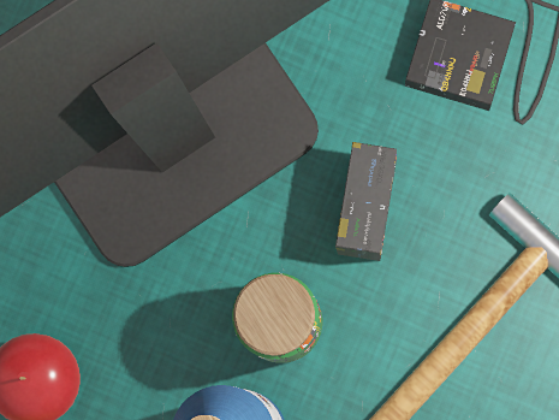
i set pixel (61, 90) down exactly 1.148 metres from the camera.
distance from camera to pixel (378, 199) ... 1.363 metres
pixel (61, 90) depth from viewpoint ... 1.148 metres
